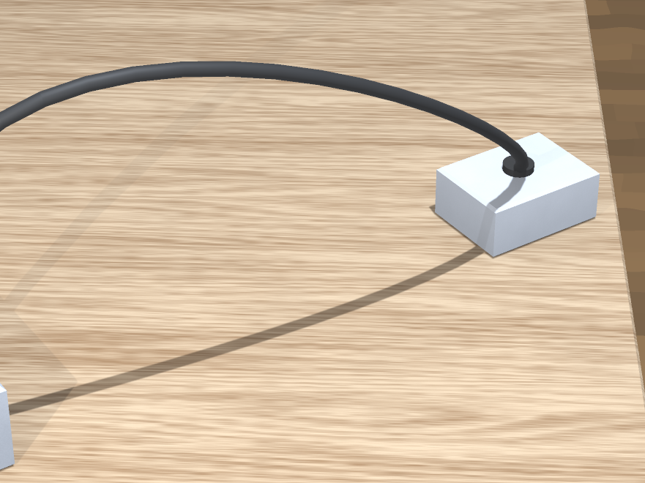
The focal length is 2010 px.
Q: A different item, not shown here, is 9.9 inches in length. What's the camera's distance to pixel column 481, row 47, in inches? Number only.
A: 61.2
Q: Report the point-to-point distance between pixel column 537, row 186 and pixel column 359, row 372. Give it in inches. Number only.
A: 7.7
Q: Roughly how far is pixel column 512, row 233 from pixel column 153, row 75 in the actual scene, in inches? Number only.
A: 14.2
